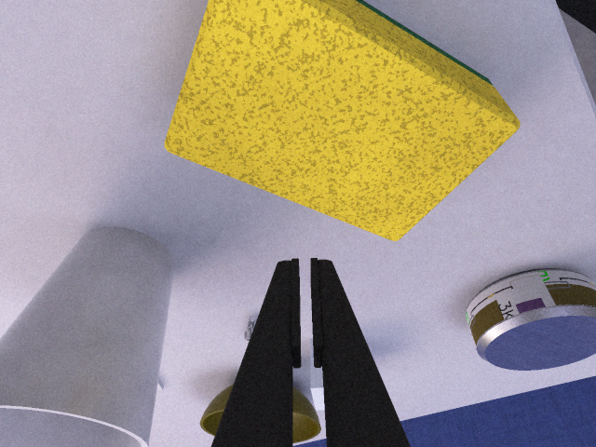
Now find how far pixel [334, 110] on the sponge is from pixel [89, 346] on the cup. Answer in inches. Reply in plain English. Around 5.8 inches, point to point.
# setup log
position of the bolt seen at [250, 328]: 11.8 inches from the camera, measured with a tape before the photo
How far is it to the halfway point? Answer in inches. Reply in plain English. It works out to 5.9 inches.
